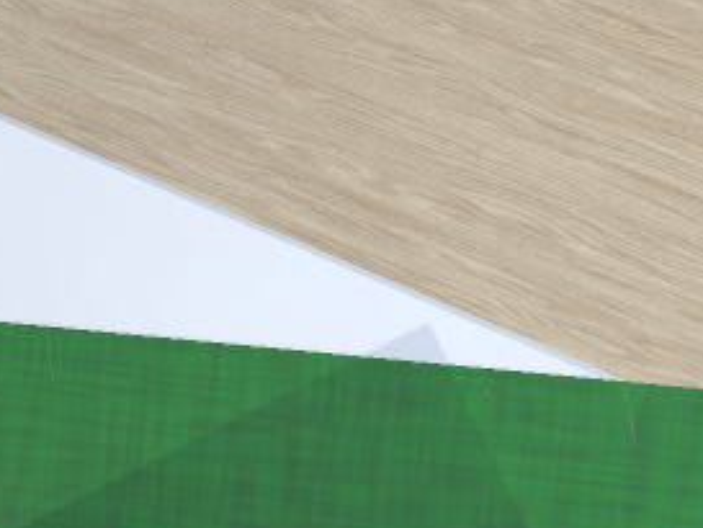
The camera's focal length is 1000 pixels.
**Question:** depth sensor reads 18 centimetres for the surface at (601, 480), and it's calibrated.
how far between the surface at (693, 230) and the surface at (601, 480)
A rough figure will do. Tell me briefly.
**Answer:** Straight line: 49 centimetres.

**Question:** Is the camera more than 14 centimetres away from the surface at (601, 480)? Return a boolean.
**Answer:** True

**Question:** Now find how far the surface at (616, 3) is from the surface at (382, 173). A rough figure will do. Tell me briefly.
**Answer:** Straight line: 18 centimetres.

